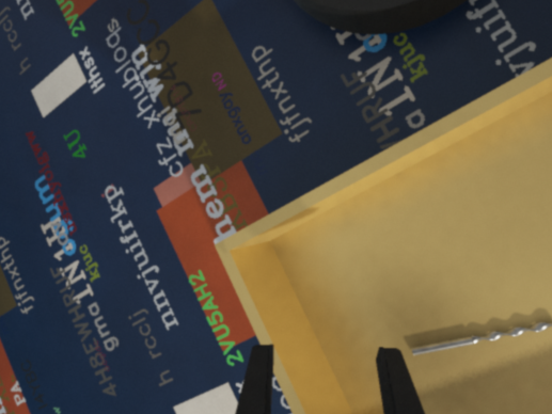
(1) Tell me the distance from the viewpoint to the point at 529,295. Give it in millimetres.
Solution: 157 millimeters
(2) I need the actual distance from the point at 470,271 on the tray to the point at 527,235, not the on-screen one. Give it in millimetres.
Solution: 26 millimeters
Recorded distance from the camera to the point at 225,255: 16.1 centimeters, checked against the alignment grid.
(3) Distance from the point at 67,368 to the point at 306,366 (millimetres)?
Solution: 161 millimeters
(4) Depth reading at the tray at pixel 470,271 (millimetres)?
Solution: 166 millimeters
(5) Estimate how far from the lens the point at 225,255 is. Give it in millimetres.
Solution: 161 millimeters
